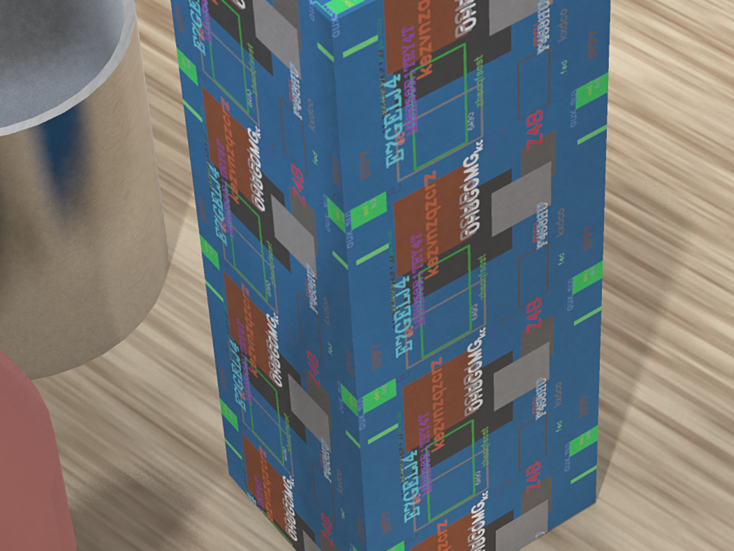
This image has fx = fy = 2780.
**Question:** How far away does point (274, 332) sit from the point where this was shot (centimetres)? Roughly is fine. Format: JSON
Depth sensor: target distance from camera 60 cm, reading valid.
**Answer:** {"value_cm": 60}

